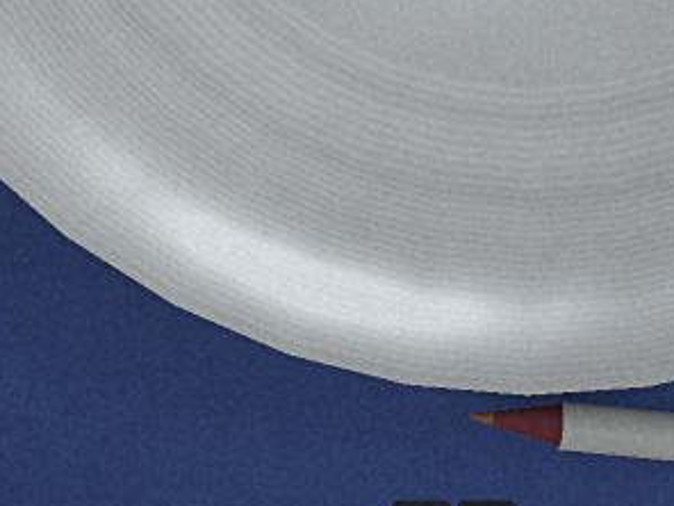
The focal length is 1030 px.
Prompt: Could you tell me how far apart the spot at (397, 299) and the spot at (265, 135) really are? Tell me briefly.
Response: roughly 4 centimeters

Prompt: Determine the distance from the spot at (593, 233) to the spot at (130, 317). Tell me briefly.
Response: Roughly 10 centimeters in a straight line.

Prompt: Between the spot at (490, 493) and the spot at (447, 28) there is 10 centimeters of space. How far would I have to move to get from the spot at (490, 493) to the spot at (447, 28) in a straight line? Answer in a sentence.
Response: I get 10 centimeters.

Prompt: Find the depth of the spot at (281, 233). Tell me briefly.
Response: 19 centimeters.

